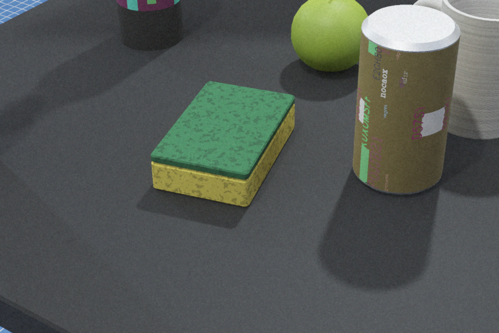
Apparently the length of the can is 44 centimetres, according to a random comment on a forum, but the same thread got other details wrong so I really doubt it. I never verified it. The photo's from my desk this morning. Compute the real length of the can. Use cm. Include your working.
Distance ≈ 65.5 cm
Endpoints: (390, 193), (414, 5)
Apparent size = √((414 − 390)² + (193 − 5)²) = 190 px
Focal length ≈ 930 px
Real size = distance × apparent size ÷ focal length = 65.5 × 190 ÷ 930 = 13.4 cm
